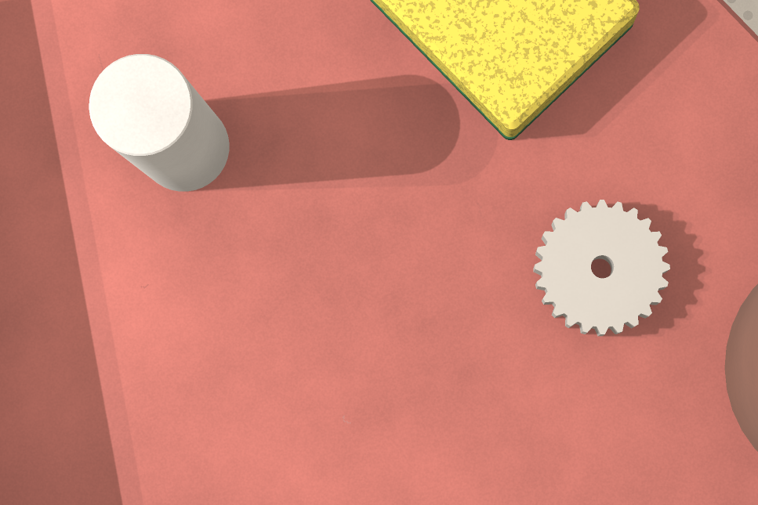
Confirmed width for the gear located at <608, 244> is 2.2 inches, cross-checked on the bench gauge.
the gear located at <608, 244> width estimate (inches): 2.2
